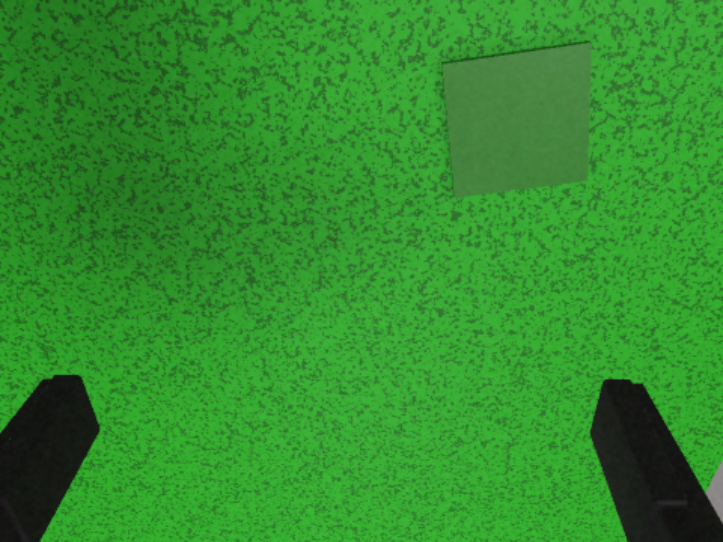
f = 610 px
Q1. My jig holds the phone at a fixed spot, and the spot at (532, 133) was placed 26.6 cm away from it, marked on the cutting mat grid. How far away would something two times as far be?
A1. 53.2 cm

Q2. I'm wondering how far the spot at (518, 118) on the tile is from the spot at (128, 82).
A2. about 17 cm

